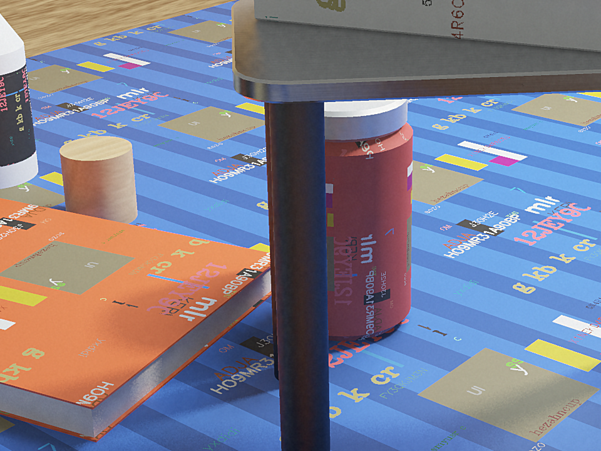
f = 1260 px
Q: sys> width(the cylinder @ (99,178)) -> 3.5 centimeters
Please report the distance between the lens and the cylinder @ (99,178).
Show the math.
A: True size ≈ 3.5 cm (your figure)
Edge pixels: (63, 184), (134, 178)
Size in the image = √((134 - 63)² + (184 - 178)²) = 71 px
Depth = focal length · true size / size in the image = 1260 · 3.5 / 71 = 62.1 cm
